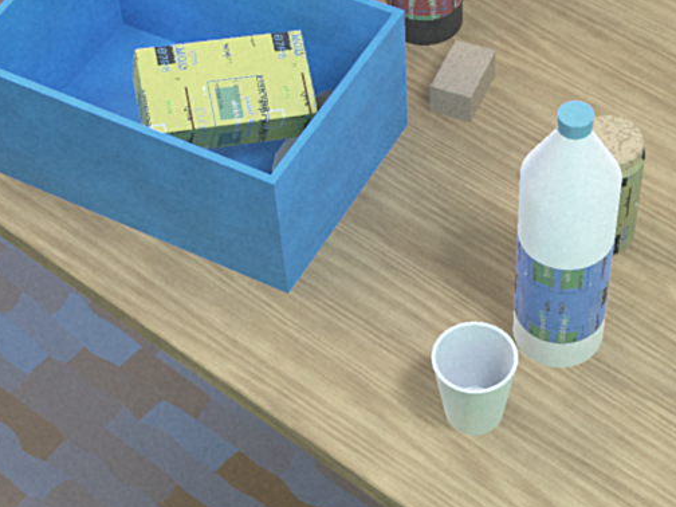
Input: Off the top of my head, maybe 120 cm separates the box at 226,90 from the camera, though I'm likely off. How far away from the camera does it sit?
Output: 162 cm
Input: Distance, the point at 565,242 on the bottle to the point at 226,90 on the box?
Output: 42 cm
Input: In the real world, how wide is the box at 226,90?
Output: 11 cm
